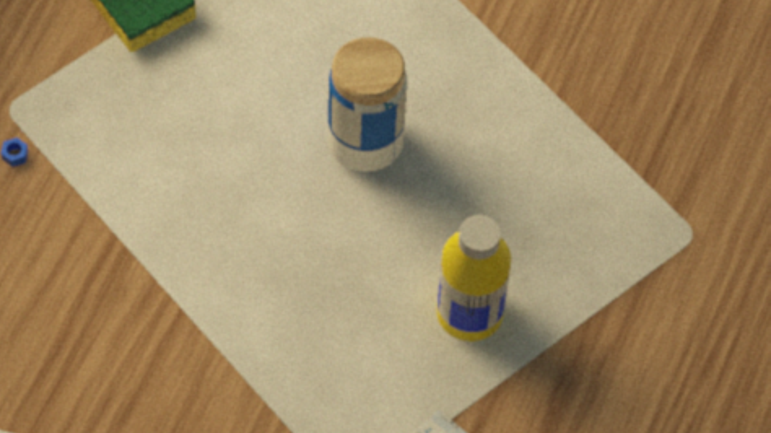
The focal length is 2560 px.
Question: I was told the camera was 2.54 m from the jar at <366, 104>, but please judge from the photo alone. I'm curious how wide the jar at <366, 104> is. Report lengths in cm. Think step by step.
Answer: Depth ≈ 196.6 cm
Endpoints: (329, 102), (406, 105)
Apparent span = sqrt((406 - 329)^2 + (105 - 102)^2) = 77 px
Real span = depth * apparent span / focal length = 196.6 * 77 / 2560 = 5.9 cm
